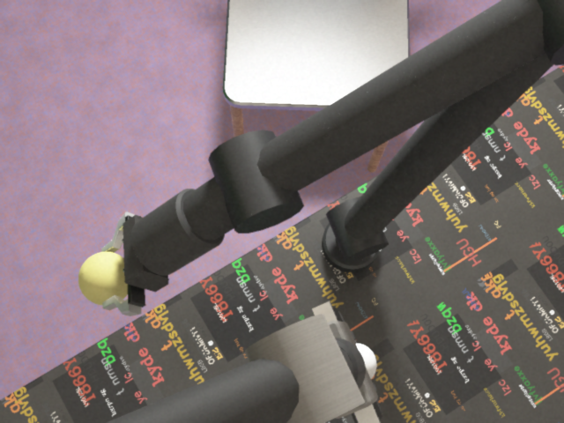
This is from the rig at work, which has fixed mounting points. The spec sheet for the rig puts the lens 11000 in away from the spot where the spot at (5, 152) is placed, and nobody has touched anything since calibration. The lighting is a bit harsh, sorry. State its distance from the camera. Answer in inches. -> That 11000 in doesn't fit this picture. I'd estimate 83.3 in.
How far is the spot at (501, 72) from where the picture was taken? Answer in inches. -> 21.4 in.
